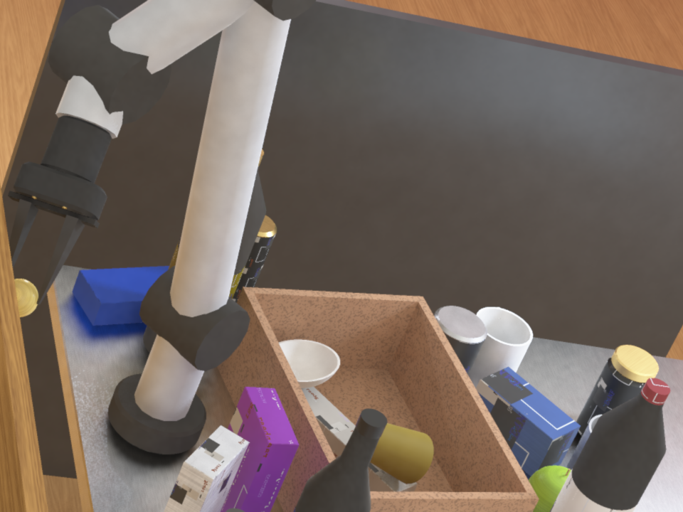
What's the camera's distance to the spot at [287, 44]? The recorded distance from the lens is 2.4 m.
2.4 m.
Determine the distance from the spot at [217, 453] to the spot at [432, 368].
0.4 m.
